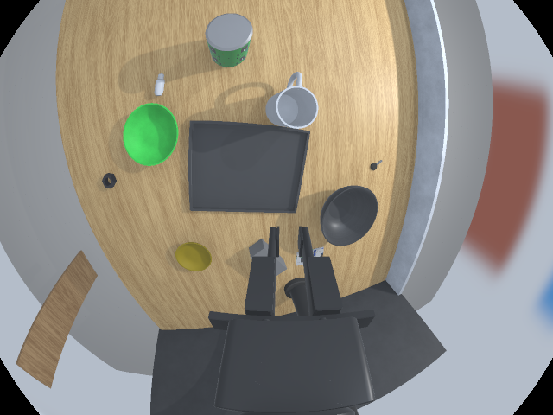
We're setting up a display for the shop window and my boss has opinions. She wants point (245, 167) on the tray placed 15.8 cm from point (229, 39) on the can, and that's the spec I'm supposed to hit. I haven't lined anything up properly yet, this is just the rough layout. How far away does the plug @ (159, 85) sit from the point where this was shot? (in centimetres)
about 28.2 cm
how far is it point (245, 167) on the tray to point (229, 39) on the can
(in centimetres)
about 26.2 cm
